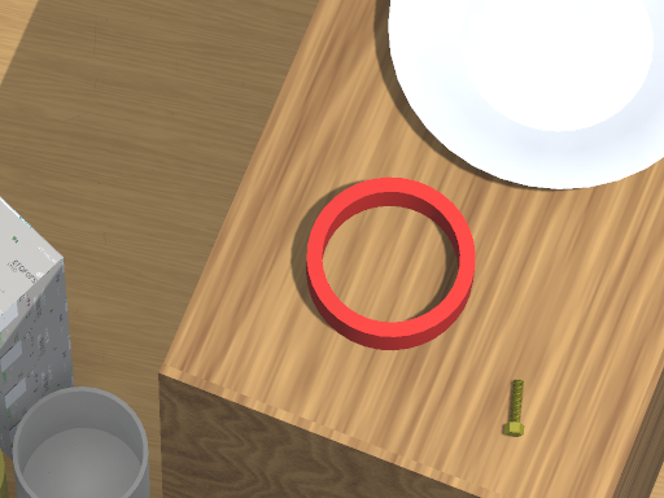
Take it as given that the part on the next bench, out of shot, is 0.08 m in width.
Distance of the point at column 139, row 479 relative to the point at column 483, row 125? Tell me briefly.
Close to 0.49 m.
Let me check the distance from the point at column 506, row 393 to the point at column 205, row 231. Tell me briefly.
approx 0.61 m
